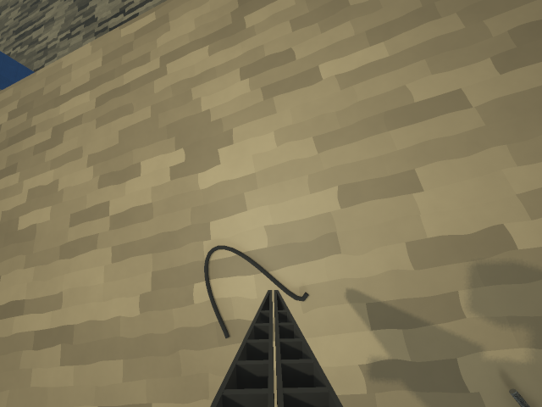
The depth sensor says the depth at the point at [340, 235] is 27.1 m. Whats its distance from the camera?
That 27.1 m doesn't fit this picture. I'd estimate 27.1 cm.

